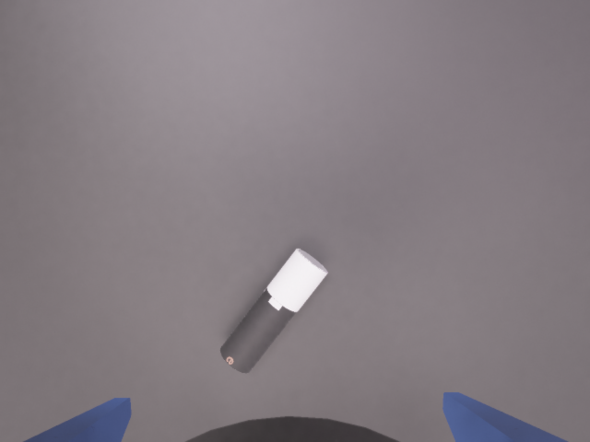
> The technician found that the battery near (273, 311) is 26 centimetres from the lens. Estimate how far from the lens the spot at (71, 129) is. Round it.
about 26 centimetres
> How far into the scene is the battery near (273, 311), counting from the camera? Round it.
26 centimetres
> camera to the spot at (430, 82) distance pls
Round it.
about 27 centimetres
